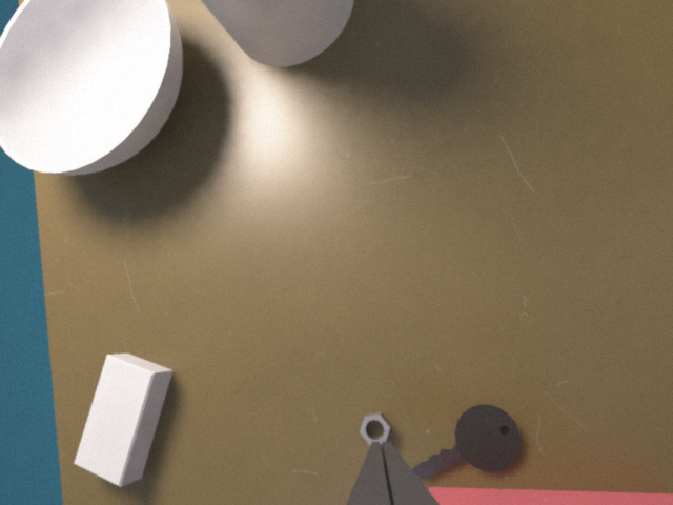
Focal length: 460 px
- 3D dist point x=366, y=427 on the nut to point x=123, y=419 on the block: 12.9 centimeters
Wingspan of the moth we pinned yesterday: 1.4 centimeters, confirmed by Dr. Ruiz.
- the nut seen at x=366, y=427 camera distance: 21.7 centimeters
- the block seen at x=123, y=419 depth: 24.2 centimeters
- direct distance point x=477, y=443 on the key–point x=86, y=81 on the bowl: 31.9 centimeters
